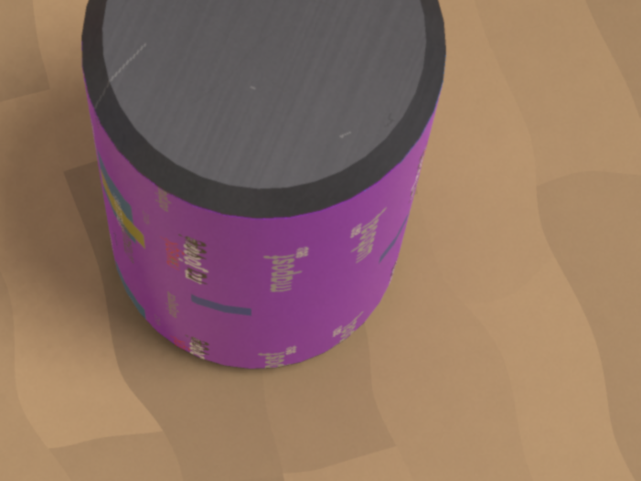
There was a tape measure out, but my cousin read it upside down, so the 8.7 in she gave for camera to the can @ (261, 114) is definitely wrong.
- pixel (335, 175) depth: 15.7 in
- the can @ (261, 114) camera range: 15.8 in
